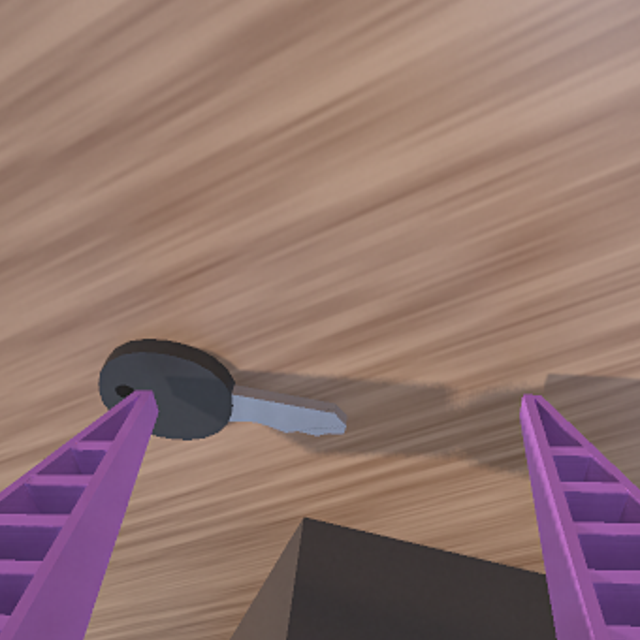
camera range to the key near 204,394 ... 12.4 centimeters.
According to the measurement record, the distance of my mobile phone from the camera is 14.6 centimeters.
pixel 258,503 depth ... 15.5 centimeters.
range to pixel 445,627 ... 14.8 centimeters.
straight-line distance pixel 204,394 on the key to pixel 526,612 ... 10.1 centimeters.
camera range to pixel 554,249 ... 9.6 centimeters.
